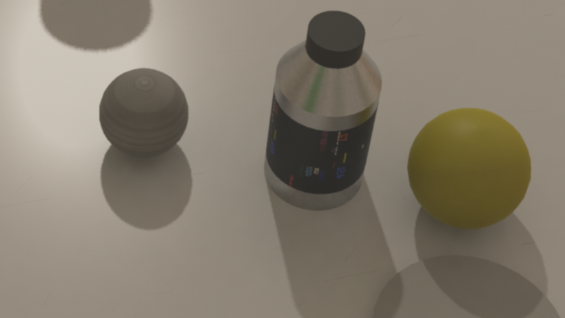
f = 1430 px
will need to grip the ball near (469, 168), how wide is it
65 millimeters
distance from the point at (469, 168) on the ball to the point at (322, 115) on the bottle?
83 millimeters
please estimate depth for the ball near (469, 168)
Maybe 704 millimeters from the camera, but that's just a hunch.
754 millimeters
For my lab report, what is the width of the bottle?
56 millimeters
